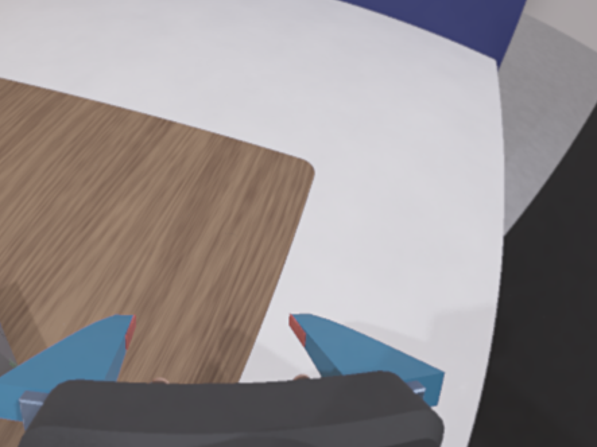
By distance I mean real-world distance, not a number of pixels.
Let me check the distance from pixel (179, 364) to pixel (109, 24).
0.456 m
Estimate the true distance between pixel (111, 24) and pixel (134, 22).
0.032 m
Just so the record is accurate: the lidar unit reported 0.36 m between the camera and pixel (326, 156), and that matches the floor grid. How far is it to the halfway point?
0.18 m
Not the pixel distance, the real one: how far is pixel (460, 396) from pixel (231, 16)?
0.516 m
